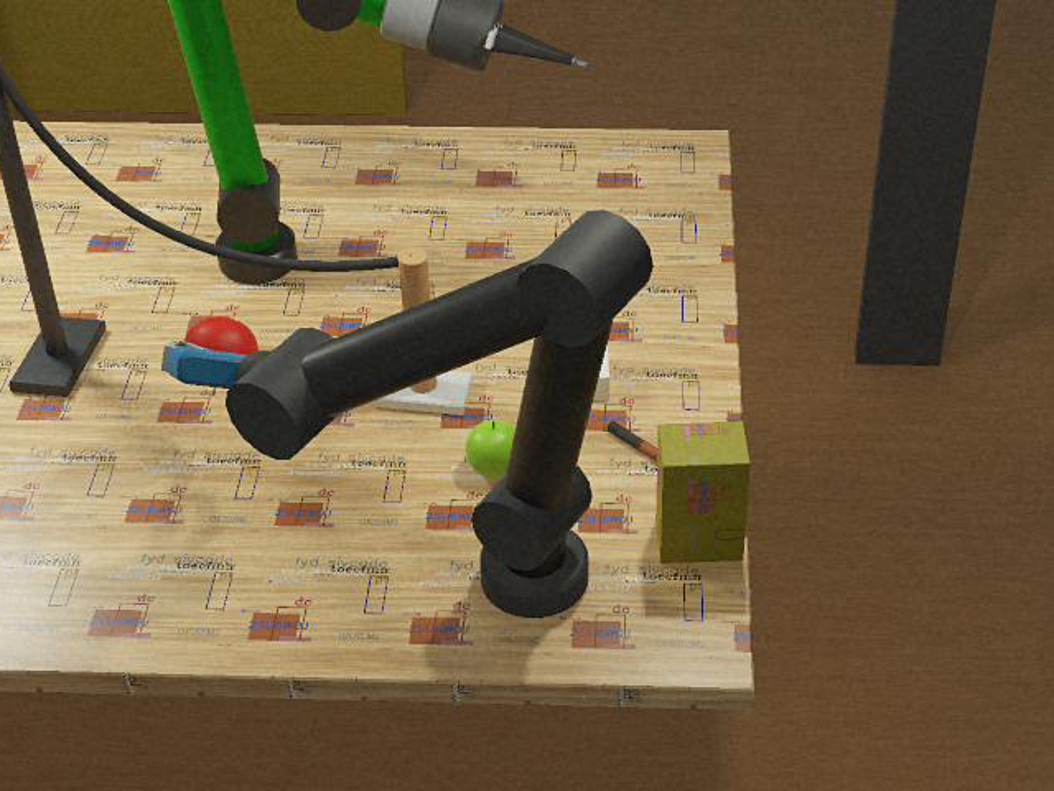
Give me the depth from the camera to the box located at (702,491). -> About 170 cm.
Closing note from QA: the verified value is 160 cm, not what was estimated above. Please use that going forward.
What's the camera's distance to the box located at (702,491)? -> 160 cm.
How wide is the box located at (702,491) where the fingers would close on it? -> About 8 cm.
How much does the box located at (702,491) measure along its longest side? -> About 13 cm.
